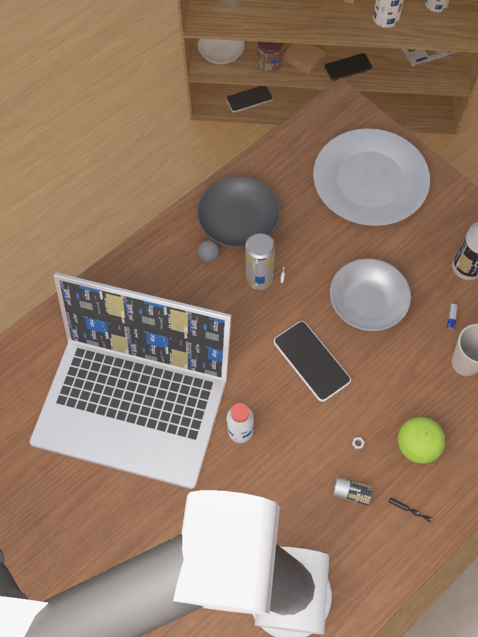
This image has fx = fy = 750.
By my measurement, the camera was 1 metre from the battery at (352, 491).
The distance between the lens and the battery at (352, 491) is 1 metre.
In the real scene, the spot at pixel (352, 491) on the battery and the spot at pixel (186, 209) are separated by 0.51 metres, point to point.
